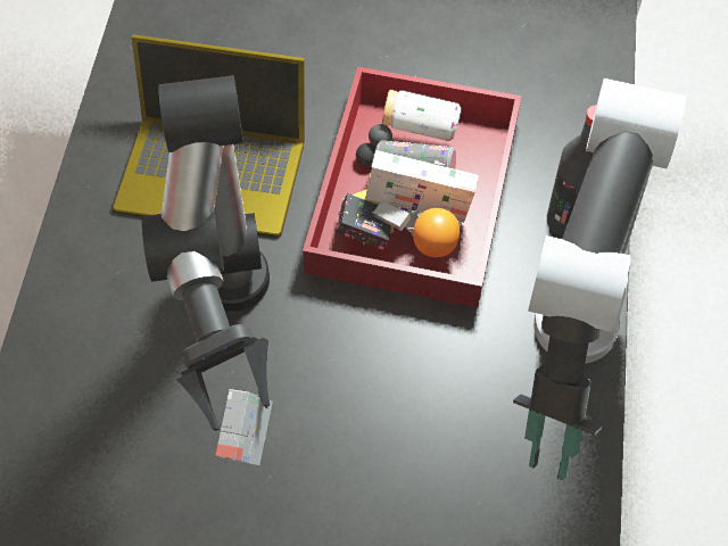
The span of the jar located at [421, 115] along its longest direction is 0.13m.
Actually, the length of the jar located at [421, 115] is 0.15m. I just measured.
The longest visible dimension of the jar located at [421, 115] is 0.15m.
